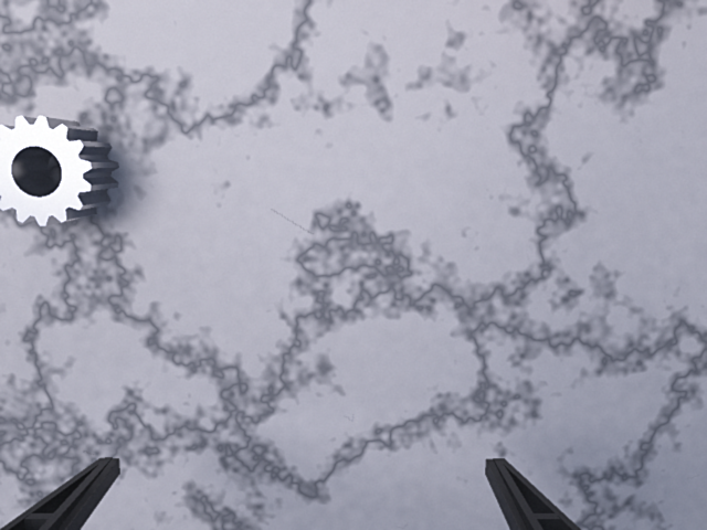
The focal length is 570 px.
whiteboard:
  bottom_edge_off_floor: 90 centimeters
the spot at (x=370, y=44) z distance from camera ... 17.5 centimeters.
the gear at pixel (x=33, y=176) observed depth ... 17.3 centimeters.
